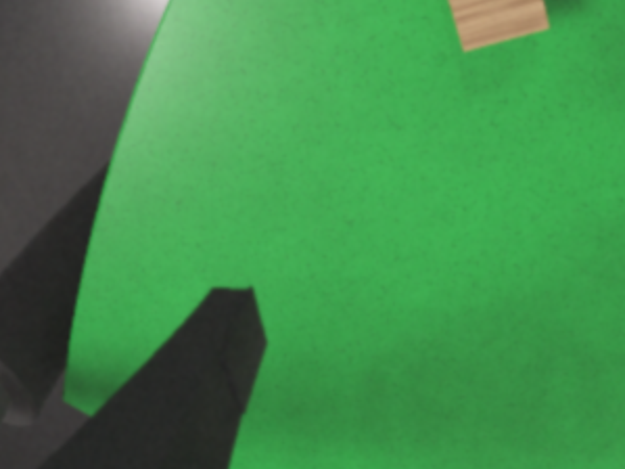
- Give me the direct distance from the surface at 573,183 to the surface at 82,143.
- 100.3 cm.
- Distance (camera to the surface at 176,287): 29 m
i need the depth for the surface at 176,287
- I think there's been a mix-up: it looks like 28.6 cm, not 29 m.
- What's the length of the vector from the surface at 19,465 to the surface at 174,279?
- 221.3 cm.
